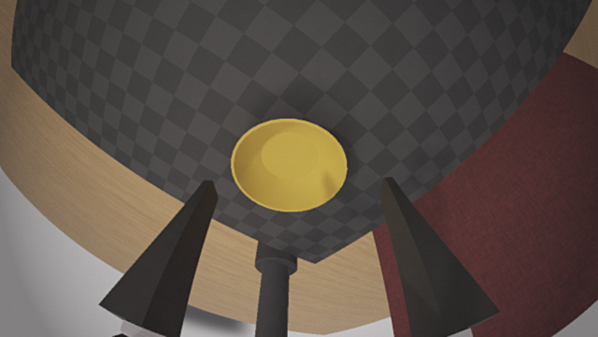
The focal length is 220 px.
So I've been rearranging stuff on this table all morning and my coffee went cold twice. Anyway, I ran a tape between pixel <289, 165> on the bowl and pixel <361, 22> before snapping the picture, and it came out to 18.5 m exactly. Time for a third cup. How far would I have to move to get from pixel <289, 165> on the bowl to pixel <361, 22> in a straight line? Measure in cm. About 18.5 centimetres, going by the photo. Is 18.5 m a typo?
